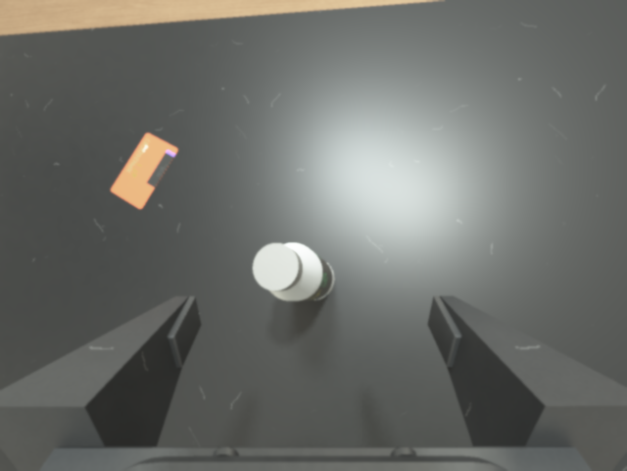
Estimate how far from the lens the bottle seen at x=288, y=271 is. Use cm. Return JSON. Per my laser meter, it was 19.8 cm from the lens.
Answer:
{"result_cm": 19.8}
